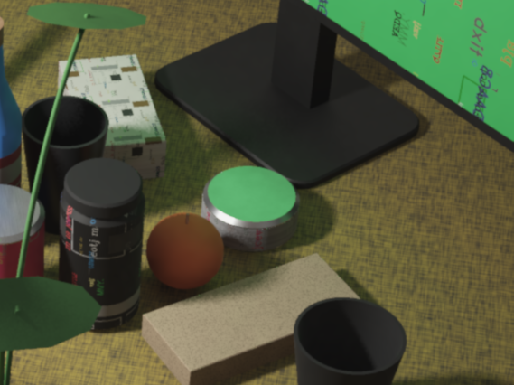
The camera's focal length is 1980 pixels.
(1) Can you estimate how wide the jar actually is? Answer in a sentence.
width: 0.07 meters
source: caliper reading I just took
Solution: The stated value is 0.07 meters.
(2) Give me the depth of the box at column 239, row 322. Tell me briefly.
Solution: 1.71 meters.
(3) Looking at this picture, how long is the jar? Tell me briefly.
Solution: 0.15 meters end to end.
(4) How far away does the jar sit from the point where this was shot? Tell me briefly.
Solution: 1.66 meters from the camera.
